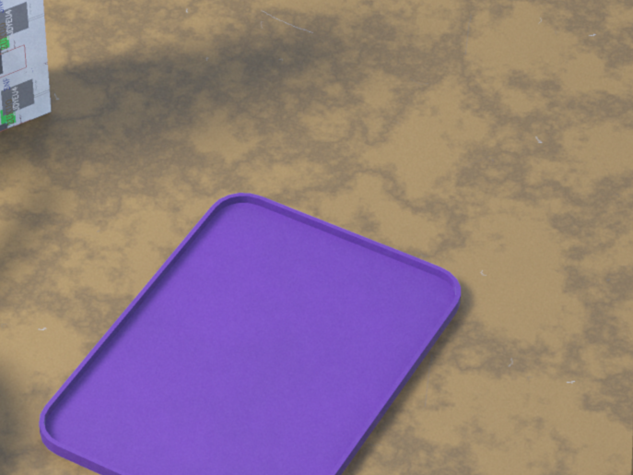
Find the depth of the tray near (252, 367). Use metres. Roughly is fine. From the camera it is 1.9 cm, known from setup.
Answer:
About 1.9 metres, going by the photo. Is 1.9 cm a typo?
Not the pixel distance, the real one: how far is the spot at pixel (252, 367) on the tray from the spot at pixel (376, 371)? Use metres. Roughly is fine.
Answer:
0.1 metres
